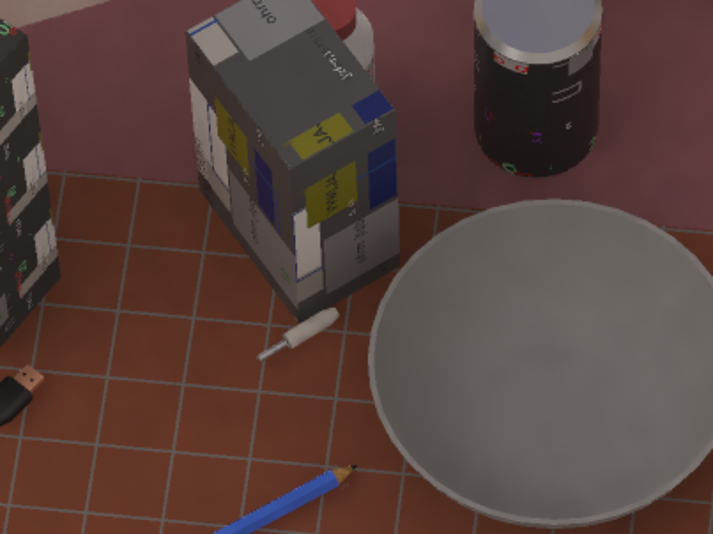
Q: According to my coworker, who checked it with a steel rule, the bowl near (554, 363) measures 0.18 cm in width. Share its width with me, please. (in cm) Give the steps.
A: 0.18 cm can't be right, so I'll go by the picture.
Distance ≈ 277.4 cm
Edges: (432, 239), (677, 484)
Apparent size = √((677 − 432)² + (484 − 239)²) = 346 px
Focal length ≈ 5430 px
Physical size = distance × apparent size ÷ focal length = 277.4 × 346 ÷ 5430 = 17.7 cm
